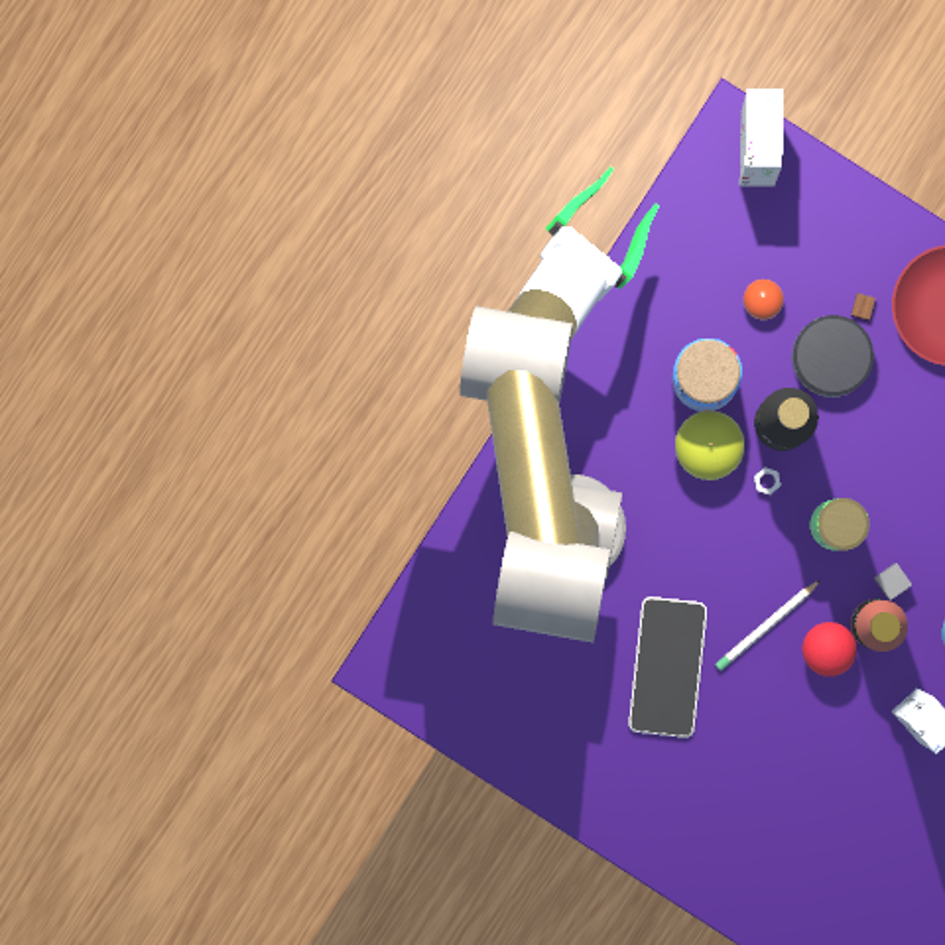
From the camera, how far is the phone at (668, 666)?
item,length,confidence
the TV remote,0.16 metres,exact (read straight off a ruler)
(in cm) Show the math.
True span: about 6.7 cm
Edge pixels: (637, 663), (700, 670)
Span in pixels = sqrt((700 - 637)^2 + (670 - 663)^2) = 63 px
Focal length: about 2990 px
Distance = focal length * true span / span in pixels = 2990 * 6.7 / 63 = 318.0 cm
